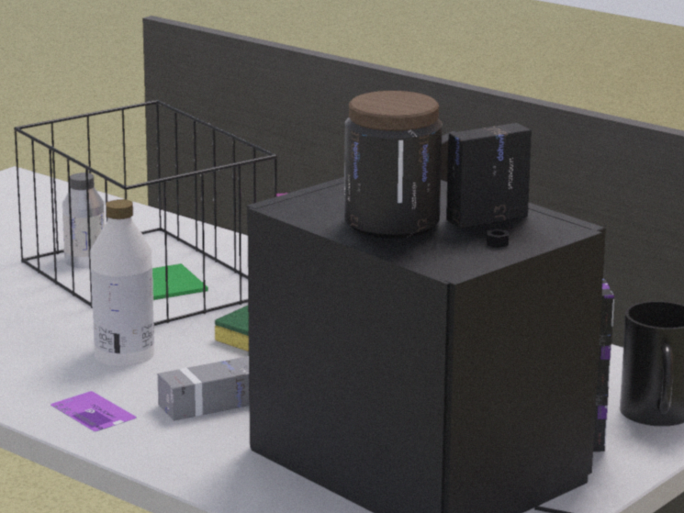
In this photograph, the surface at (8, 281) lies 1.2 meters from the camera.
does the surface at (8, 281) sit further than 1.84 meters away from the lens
No
